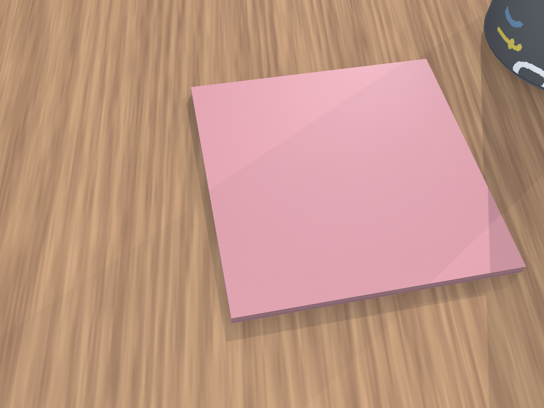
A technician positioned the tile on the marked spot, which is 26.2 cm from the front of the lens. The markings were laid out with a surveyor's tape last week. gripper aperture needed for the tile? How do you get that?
Depth = 26.2 cm, as given
Edge pixels: (211, 205), (474, 159)
Apparent span = sqrt((474 - 211)^2 + (205 - 159)^2) = 267 px
Focal length: about 600 px
True span = depth * apparent span / focal length = 26.2 * 267 / 600 = 11.7 cm
